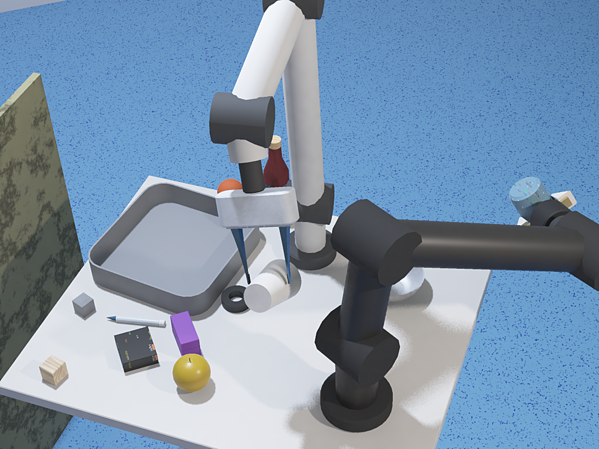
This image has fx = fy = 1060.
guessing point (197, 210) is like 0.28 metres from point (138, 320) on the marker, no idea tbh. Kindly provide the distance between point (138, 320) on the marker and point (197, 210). Looks like 0.38 metres.
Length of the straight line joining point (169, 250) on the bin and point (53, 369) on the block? Roughly 0.43 metres.
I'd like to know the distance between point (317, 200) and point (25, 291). My estimate is 0.9 metres.
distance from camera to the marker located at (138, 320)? Close to 2.29 metres.
